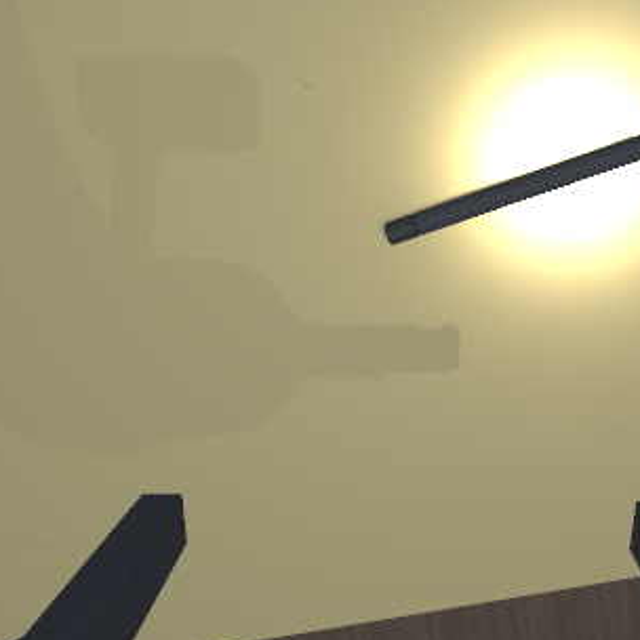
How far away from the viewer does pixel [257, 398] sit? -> 26.3 cm
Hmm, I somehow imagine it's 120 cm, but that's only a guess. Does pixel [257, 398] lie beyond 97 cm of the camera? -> no
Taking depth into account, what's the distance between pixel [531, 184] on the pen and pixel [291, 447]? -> 15.5 cm
